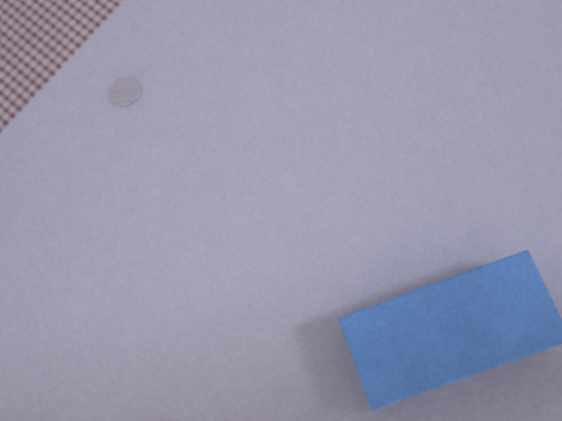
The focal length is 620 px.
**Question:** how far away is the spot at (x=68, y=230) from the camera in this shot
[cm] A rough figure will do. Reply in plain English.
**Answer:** Depth: 33 cm.

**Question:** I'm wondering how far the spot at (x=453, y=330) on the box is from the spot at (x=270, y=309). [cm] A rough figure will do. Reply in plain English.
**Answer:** Around 9 cm.

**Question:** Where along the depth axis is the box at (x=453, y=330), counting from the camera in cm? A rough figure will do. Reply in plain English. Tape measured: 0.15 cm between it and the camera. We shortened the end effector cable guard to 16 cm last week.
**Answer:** It looks closer to 26 cm, so I'd double-check that 0.15 cm.

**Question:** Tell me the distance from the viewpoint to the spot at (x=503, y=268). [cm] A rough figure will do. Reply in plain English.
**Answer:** Close to 26 cm.

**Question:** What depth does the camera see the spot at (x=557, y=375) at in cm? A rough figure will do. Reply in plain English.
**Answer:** Looks like 27 cm.

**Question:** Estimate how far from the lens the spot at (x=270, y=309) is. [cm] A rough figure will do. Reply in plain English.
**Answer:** It's about 30 cm away.

